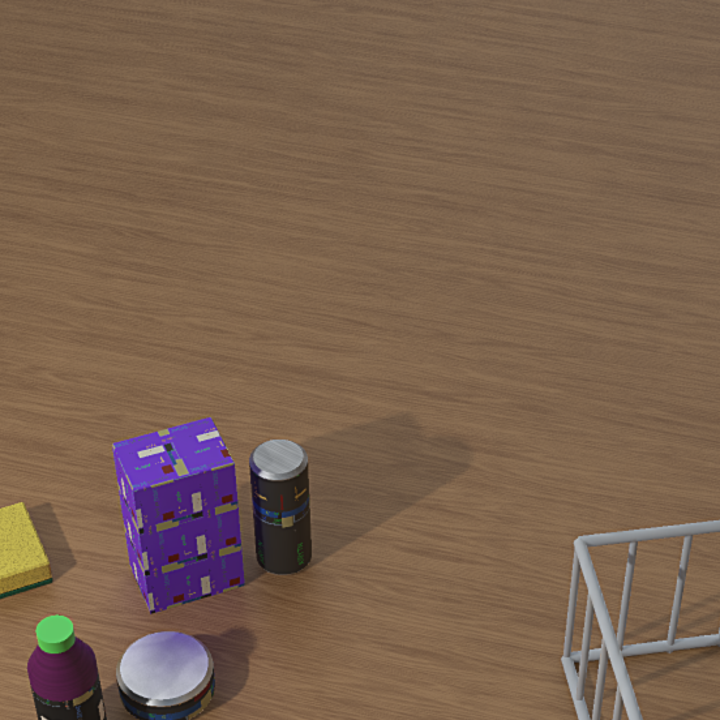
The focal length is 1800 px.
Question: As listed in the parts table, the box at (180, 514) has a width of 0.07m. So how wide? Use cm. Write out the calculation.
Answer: Actual size: about 7.0 cm (given)
Answer: 7.0 cm
